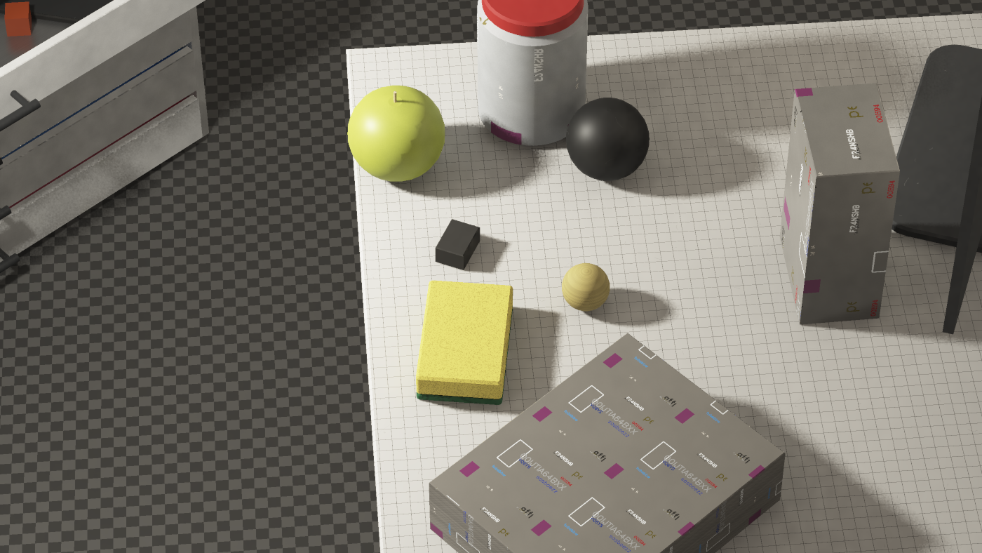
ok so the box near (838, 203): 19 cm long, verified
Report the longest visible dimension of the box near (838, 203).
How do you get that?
Real size = 19.0 cm (given)
No estimate is needed, so the answer is 19.0 cm.
